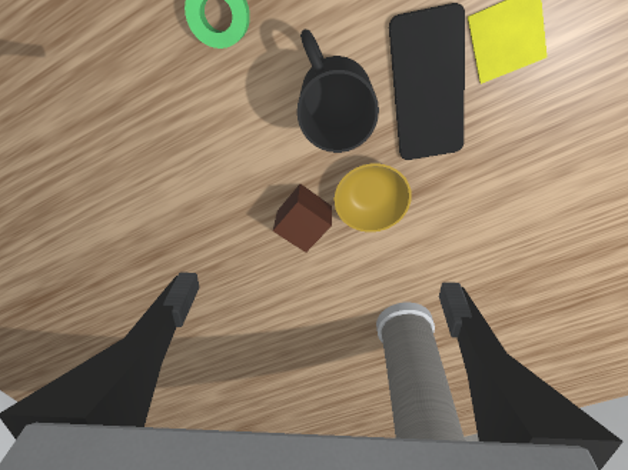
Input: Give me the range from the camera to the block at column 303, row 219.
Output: About 49cm
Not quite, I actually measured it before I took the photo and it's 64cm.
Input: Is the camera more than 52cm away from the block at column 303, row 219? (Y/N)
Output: Y
